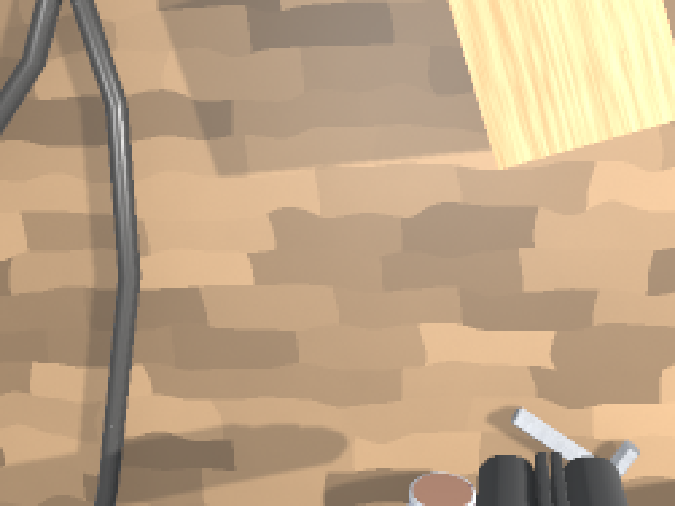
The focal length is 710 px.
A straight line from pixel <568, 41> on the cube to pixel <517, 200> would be 2.3 in long.
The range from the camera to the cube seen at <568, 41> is 5.2 in.
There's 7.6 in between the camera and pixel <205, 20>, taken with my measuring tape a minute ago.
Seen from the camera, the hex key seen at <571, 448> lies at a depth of 7.5 in.
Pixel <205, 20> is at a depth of 7.6 in.
